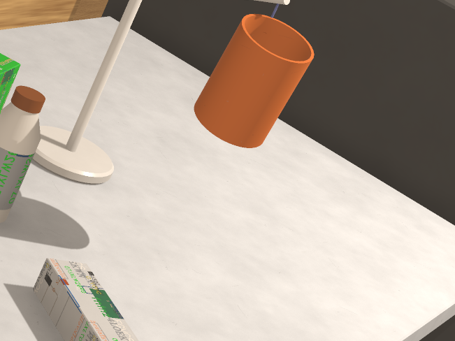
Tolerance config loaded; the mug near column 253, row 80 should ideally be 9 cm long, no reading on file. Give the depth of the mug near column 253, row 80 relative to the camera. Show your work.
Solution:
Actual size ≈ 12.7 cm
Endpoints: (219, 137), (286, 24)
Size in the image = sqrt((286 - 219)^2 + (137 - 24)^2) = 131 px
Focal length ≈ 1580 px
Distance from the camera = focal length * actual size / size in the image = 1580 * 12.7 / 131 = 153.2 cm
